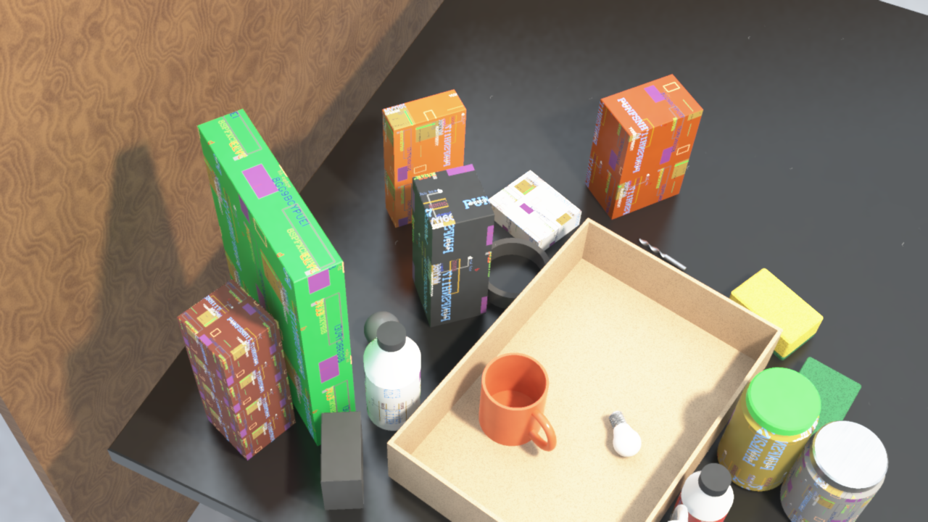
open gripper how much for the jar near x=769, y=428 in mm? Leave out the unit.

76

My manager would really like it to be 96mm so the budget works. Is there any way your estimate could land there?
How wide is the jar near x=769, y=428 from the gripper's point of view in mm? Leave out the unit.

76

